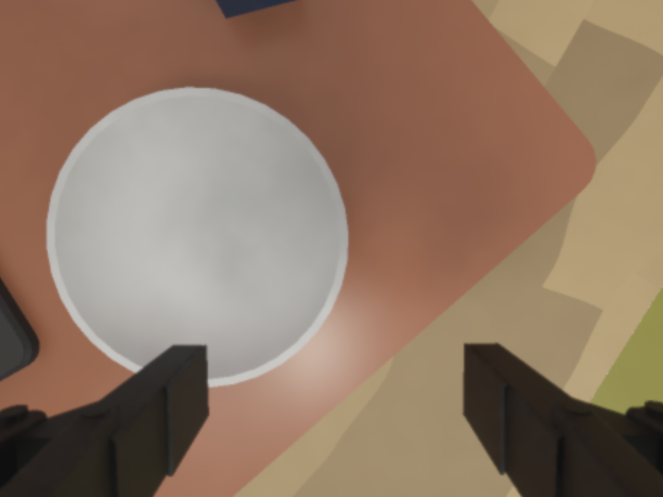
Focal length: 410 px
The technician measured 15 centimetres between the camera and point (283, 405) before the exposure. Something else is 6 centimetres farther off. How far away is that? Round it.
21 centimetres.
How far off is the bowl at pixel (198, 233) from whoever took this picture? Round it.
14 centimetres.
